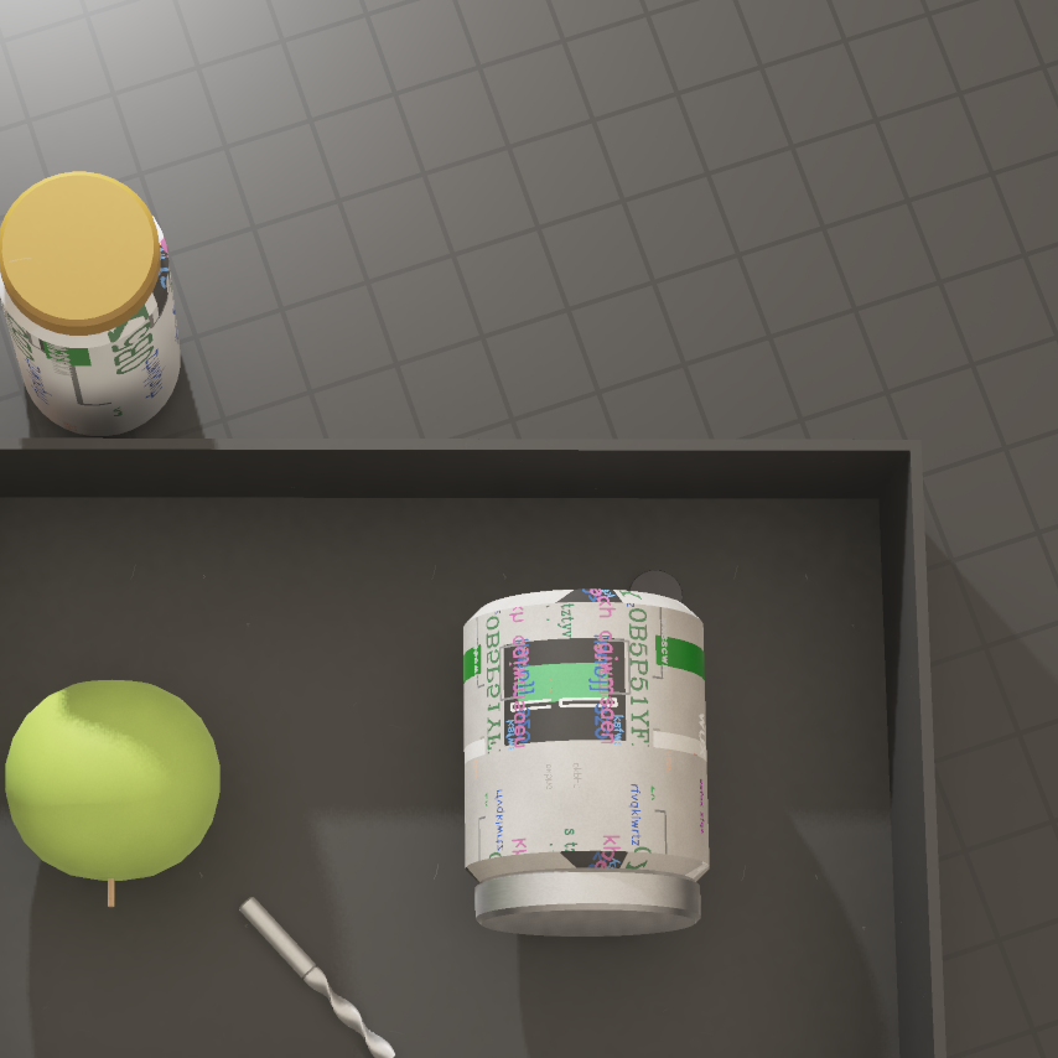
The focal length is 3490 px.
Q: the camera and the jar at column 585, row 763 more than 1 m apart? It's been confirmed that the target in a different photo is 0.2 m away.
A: Yes.
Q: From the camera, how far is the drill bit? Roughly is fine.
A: 1.3 m.
